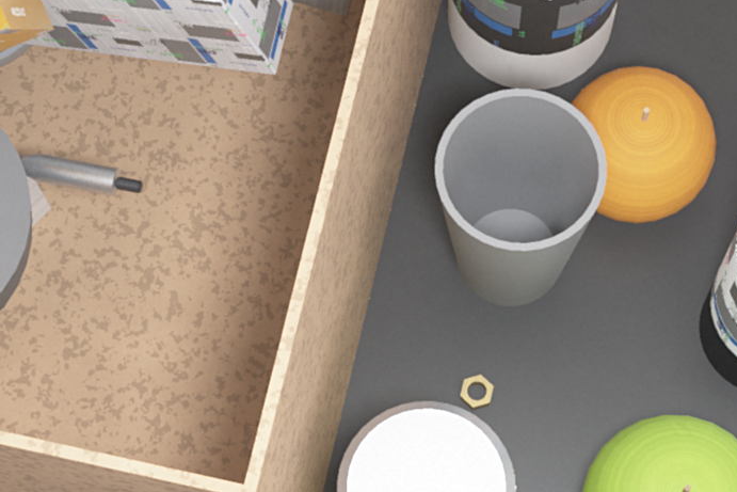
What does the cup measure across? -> 6.5cm
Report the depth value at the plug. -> The camera is 84.4cm from the plug.
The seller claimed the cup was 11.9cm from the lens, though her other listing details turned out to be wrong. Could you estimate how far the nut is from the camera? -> The depth is 87.3cm.
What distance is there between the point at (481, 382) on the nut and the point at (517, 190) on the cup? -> I get 8.5cm.
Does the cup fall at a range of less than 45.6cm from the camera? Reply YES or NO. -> NO
